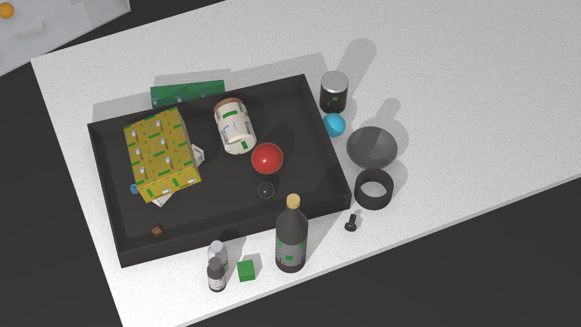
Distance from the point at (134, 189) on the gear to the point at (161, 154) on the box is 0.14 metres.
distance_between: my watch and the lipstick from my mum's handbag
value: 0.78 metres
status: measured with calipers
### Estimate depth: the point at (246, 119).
2.54 metres.

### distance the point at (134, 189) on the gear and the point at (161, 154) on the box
0.14 metres.

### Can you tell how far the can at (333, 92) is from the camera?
2.56 metres.

